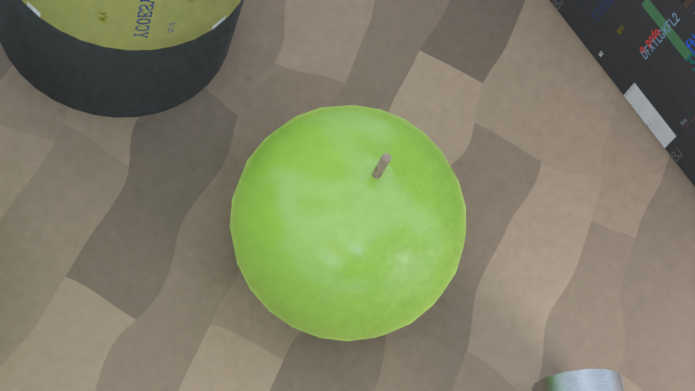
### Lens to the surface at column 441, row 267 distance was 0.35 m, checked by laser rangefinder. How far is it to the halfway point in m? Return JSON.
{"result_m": 0.175}

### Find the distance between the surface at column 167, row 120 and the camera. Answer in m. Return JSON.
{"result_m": 0.403}

